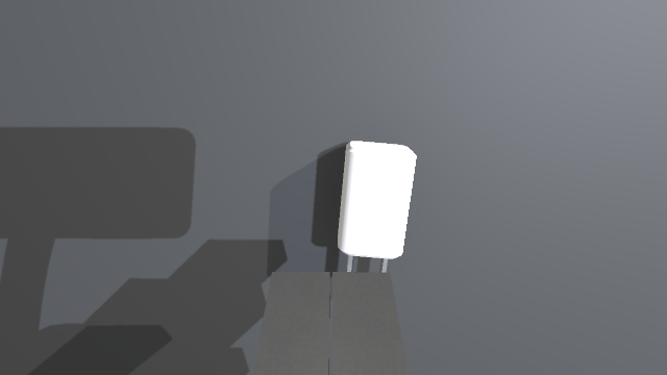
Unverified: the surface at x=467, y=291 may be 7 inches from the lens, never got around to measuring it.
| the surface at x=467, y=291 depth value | 6 inches |
